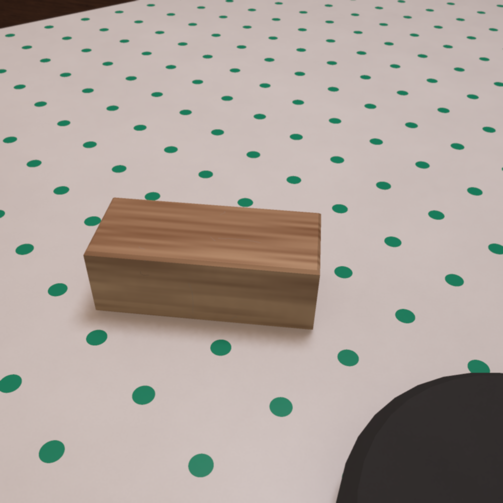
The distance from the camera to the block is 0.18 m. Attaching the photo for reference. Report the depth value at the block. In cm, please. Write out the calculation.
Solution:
Distance from the camera = 18.0 cm (as stated)
No estimate is needed, so the answer is 18.0 cm.
